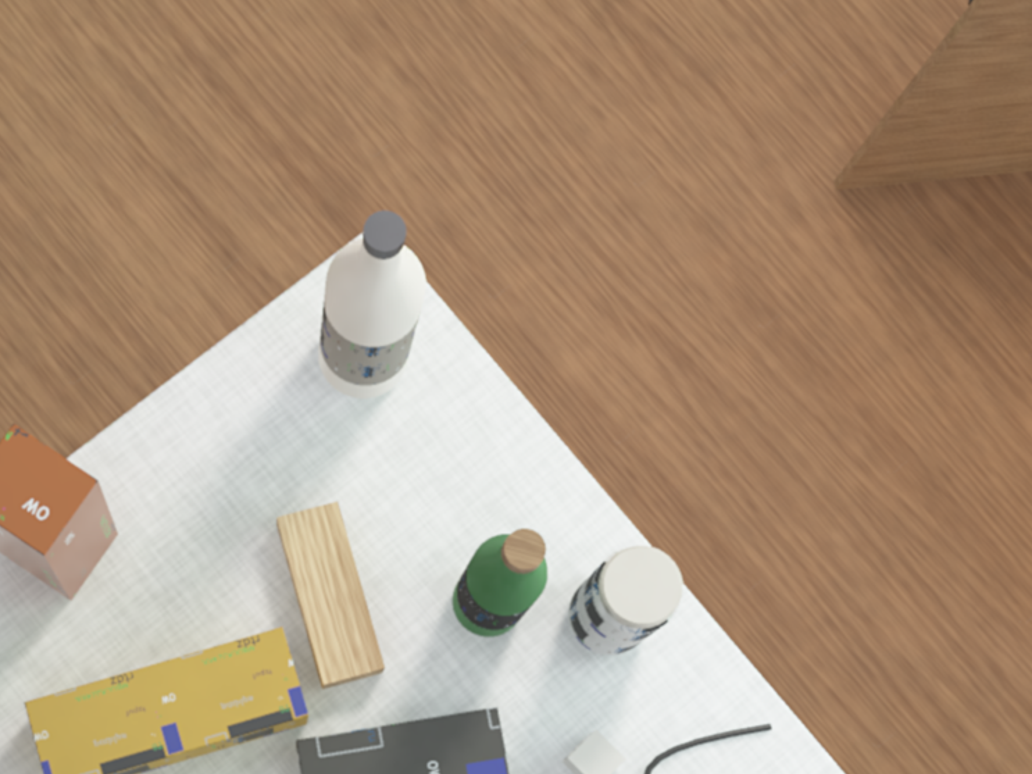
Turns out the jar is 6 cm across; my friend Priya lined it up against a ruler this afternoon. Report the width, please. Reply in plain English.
The width across the jar works out to 6 cm.
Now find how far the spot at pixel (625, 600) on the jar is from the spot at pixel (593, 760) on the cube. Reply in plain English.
As the crow flies, the spot at pixel (593, 760) on the cube to the spot at pixel (625, 600) on the jar is 15 cm.
